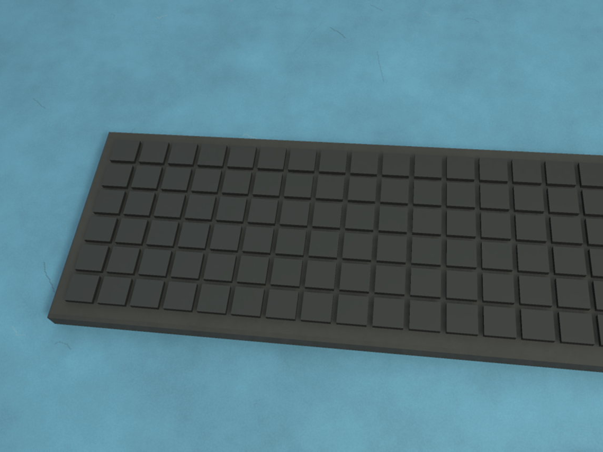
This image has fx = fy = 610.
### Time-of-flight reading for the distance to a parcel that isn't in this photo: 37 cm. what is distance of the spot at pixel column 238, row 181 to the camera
About 37 cm.

